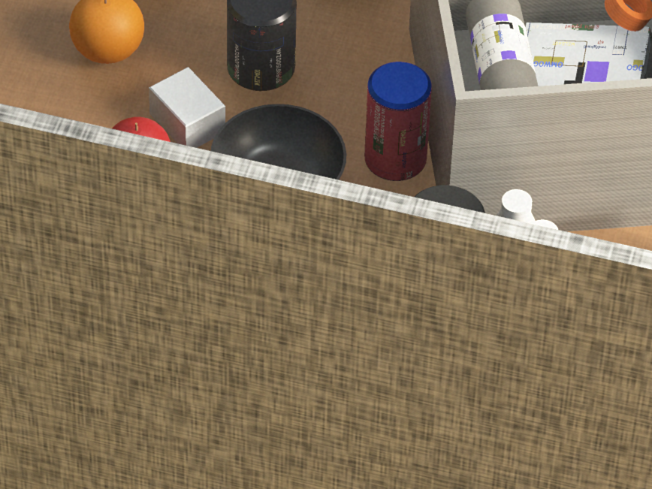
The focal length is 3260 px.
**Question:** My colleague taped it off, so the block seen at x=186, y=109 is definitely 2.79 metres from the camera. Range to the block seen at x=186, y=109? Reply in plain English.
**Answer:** That's 2.79 metres.

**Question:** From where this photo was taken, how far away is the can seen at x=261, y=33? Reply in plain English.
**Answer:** It's 2.79 metres away.

